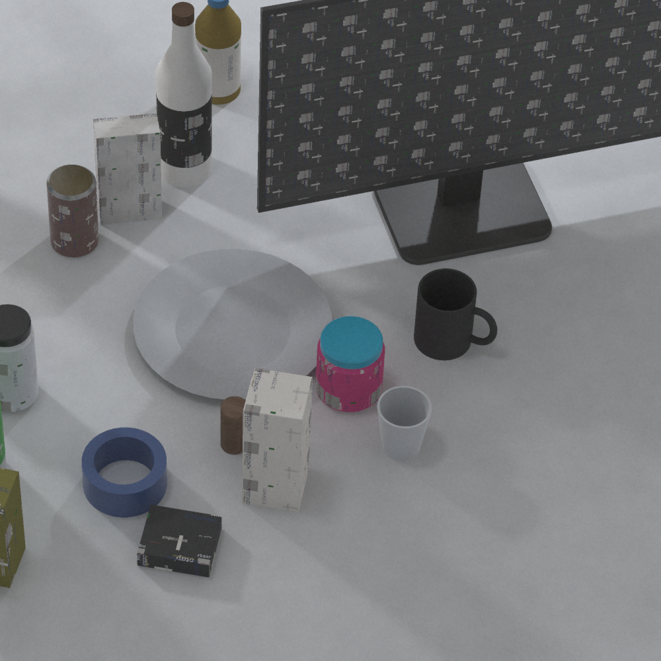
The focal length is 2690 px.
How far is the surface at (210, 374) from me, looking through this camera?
352 cm.

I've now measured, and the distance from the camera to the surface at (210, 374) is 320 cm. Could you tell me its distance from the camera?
320 cm.

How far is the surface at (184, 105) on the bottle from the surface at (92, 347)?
32 cm.

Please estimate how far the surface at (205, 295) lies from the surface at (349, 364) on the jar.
26 cm.

